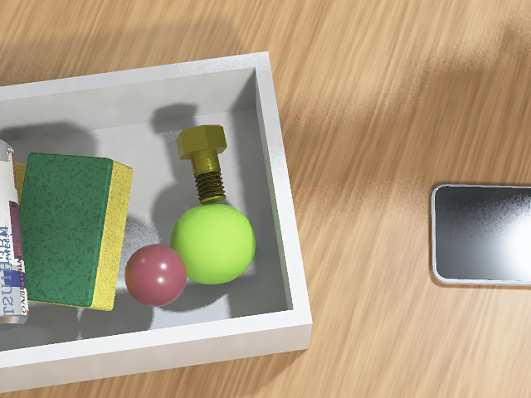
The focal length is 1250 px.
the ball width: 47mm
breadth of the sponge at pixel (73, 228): 81mm
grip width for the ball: 47mm
